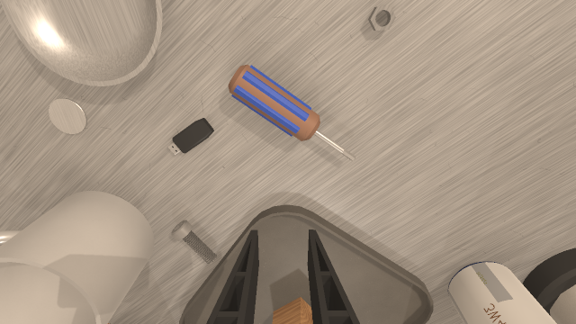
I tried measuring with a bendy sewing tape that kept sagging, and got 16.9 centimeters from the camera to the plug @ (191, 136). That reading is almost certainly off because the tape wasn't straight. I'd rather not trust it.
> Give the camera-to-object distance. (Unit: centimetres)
about 21.4 centimeters
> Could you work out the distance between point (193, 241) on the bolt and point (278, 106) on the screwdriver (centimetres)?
about 13 centimeters
